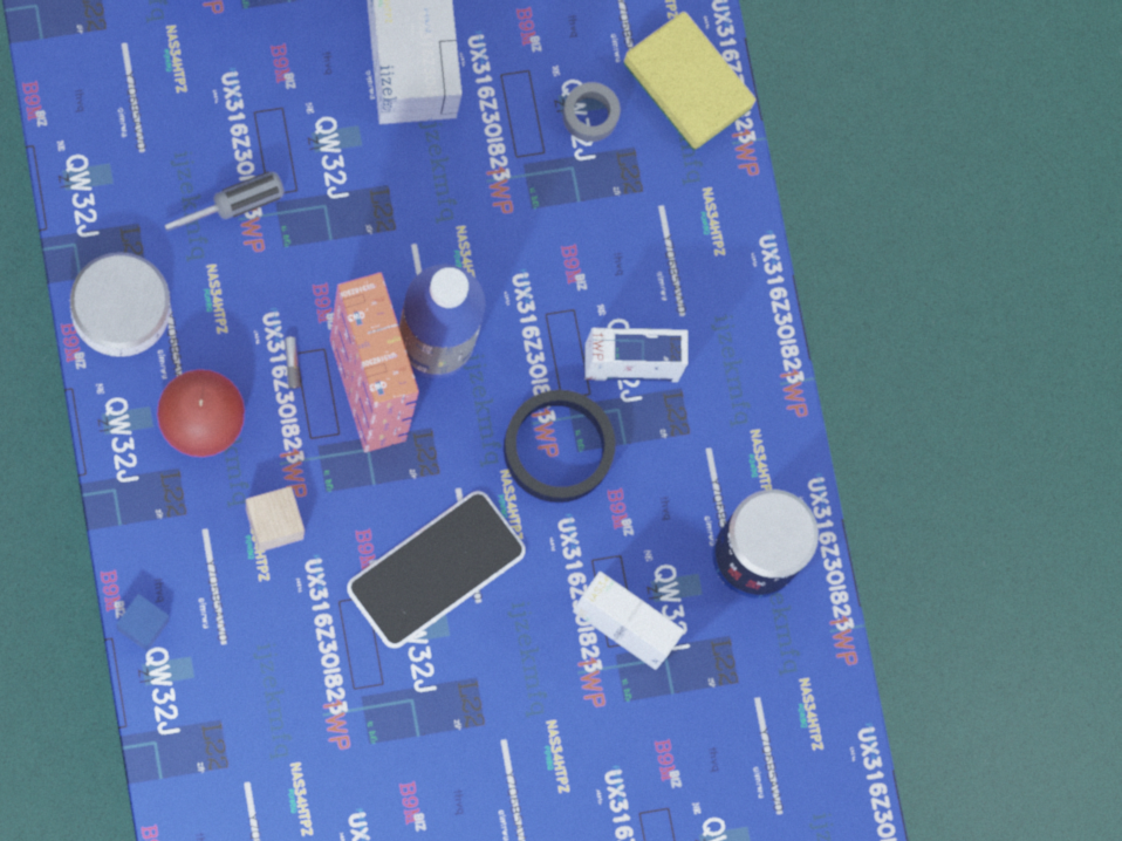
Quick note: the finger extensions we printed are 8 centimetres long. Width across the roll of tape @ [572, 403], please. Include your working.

Depth ≈ 306.1 cm
Endpoints: (510, 422), (608, 470)
Span in pixels = √((608 − 510)² + (470 − 422)²) = 109 px
Focal length ≈ 3580 px
Actual span = depth × span in pixels ÷ focal length = 306.1 × 109 ÷ 3580 = 9.3 cm
